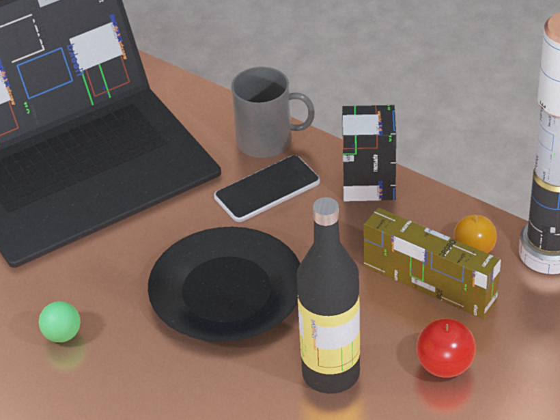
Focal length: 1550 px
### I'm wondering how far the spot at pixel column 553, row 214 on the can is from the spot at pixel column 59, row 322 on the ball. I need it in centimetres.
My estimate is 67 cm.

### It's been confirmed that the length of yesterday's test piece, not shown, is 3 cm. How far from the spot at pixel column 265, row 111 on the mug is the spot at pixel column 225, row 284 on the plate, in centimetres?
It comes to 28 cm.

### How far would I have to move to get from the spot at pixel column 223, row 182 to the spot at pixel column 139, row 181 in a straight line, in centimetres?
Straight line: 12 cm.

